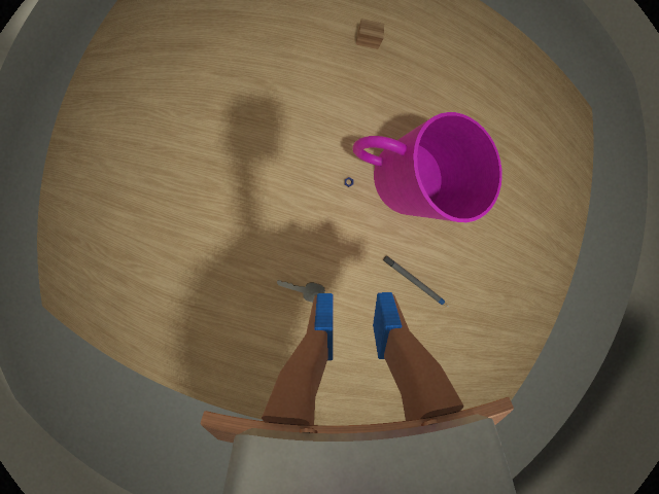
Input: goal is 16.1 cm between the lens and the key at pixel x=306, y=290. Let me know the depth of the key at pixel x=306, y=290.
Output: The camera is 27.9 cm from the key at pixel x=306, y=290.
